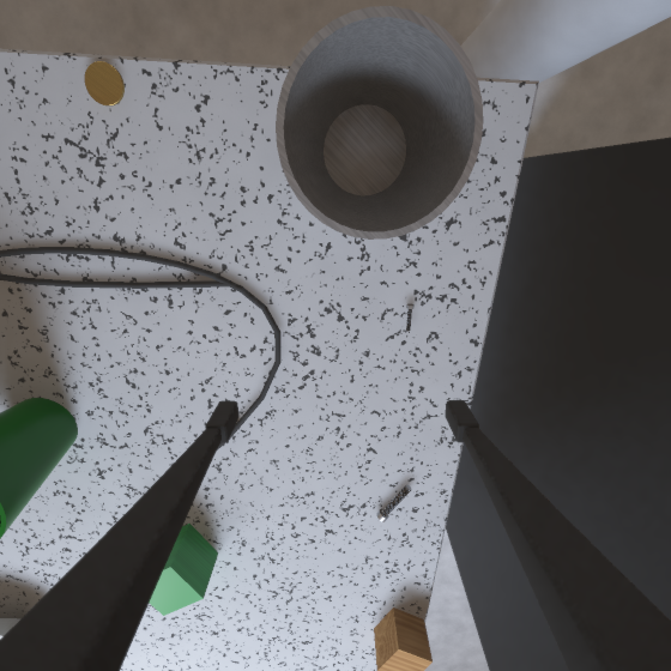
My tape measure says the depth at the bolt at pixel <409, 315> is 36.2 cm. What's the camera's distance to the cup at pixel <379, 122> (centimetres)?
30.3 cm
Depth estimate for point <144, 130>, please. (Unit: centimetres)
31.2 cm
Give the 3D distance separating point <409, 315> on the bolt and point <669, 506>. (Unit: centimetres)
55.1 cm
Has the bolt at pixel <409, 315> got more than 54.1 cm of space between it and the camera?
no
